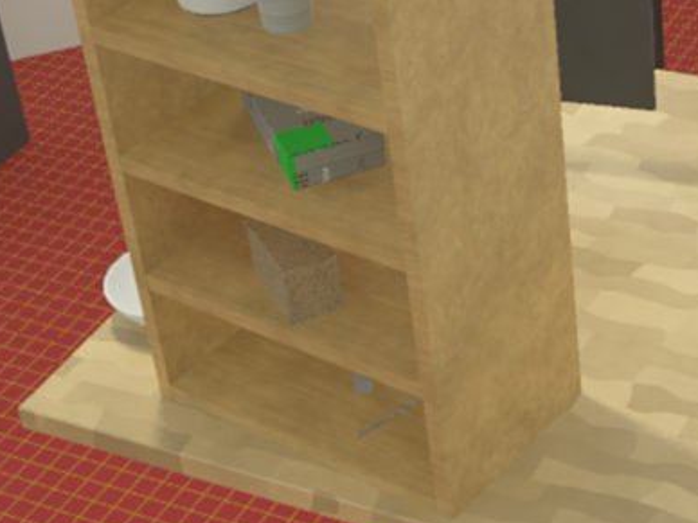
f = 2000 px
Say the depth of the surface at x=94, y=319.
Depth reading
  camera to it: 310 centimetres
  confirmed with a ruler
310 centimetres.
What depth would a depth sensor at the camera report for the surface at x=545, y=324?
169 centimetres.
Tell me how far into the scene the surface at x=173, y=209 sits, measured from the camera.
177 centimetres.
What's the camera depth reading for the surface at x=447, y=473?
163 centimetres.
